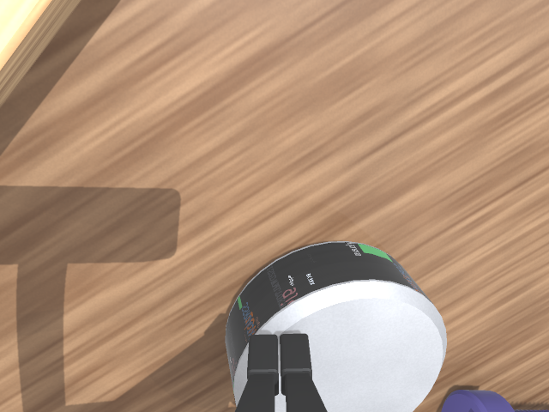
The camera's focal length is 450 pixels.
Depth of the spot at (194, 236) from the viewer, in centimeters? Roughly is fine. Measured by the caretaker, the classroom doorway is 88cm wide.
The spot at (194, 236) has a depth from the camera of 17cm.

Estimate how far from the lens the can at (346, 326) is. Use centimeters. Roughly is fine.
The can at (346, 326) is at a depth of 16cm.

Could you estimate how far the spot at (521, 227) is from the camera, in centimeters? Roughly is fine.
The distance from the camera to the spot at (521, 227) is 20cm.

